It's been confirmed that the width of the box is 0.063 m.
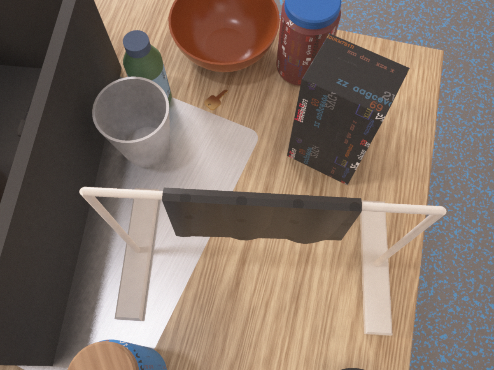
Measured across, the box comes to 0.063 m.
